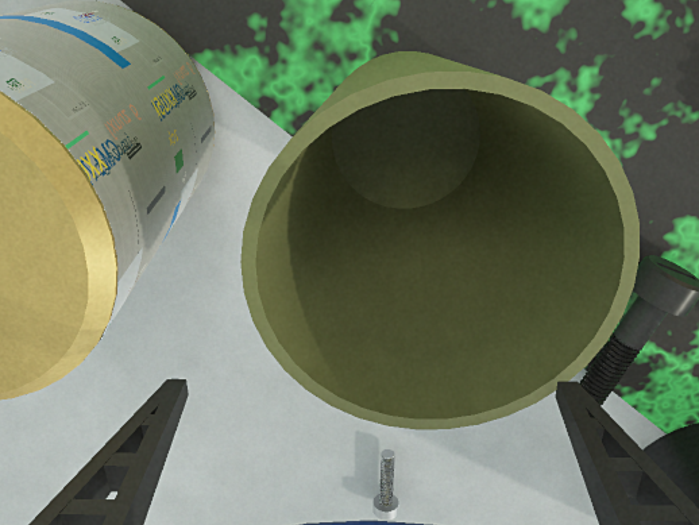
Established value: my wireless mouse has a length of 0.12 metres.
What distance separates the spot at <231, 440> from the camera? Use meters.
0.29 metres.
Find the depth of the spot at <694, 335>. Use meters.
0.26 metres.
